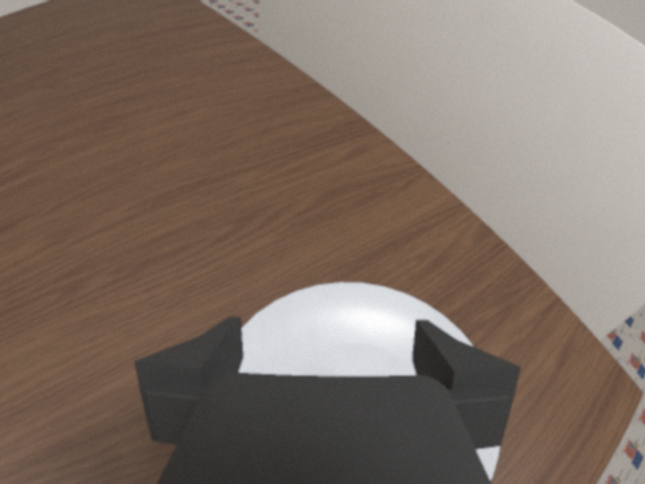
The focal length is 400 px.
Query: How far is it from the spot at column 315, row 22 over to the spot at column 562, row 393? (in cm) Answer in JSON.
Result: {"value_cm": 91.3}
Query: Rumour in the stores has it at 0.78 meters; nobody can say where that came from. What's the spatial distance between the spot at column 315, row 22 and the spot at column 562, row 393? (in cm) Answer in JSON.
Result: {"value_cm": 91.3}
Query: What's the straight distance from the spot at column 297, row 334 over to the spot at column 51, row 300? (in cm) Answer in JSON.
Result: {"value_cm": 17.1}
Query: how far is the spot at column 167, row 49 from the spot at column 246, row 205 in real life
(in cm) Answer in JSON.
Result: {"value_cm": 32.9}
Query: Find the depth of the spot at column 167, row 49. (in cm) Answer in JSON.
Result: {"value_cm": 47.3}
